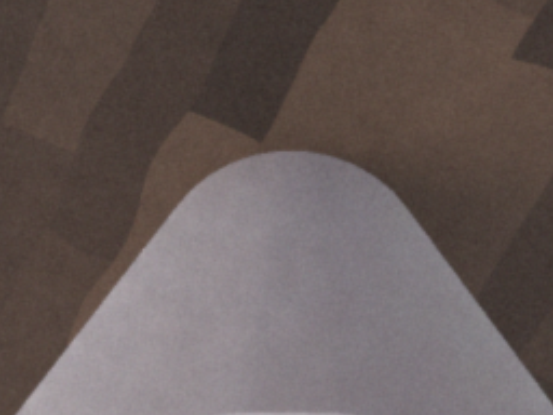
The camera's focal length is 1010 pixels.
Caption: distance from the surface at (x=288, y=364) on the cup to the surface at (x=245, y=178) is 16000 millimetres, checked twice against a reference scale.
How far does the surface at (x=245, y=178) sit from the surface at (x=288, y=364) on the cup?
About 82 millimetres, going by the photo. Is 16000 millimetres a typo?

